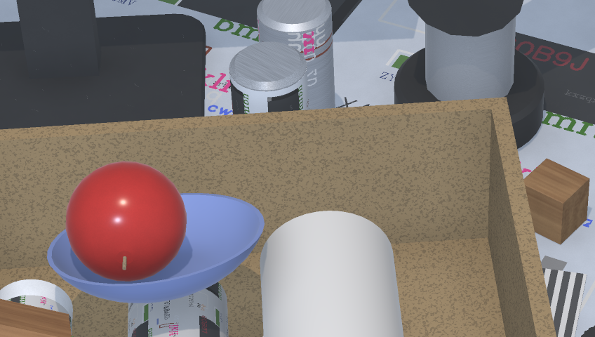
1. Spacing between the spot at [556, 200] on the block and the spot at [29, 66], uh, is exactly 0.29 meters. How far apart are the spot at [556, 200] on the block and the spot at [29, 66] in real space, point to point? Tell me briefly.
It comes to 0.29 meters.
